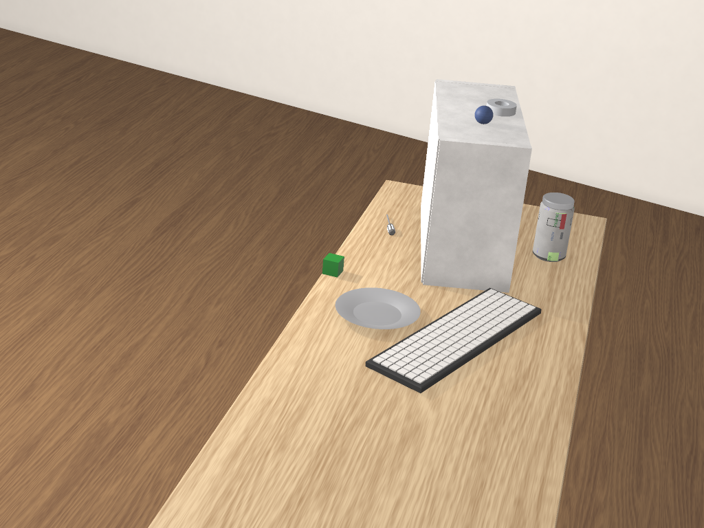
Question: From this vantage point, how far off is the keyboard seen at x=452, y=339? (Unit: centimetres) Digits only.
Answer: 216

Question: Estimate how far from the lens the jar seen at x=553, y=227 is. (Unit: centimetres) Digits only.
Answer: 251

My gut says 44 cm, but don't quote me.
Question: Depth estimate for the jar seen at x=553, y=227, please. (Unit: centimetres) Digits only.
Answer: 251

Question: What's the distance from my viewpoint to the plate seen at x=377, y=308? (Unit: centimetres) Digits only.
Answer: 228

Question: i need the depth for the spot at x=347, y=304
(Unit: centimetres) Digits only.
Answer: 228

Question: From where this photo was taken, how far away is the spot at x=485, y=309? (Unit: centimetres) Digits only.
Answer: 229

